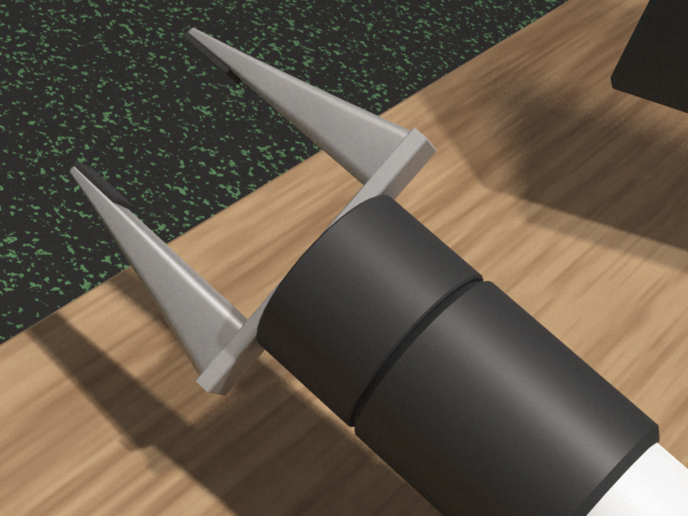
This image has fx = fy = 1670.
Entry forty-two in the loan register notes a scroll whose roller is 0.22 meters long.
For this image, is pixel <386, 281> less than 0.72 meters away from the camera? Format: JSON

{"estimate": true}

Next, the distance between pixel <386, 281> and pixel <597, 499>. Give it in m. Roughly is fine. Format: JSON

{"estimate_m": 0.09}

